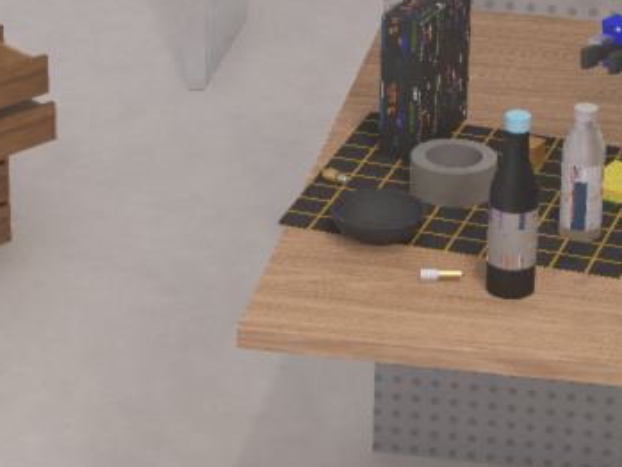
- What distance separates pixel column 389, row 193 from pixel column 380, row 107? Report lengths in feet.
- 0.7 ft
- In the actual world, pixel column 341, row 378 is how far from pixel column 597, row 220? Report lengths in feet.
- 4.5 ft
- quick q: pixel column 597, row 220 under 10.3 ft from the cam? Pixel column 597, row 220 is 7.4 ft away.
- yep
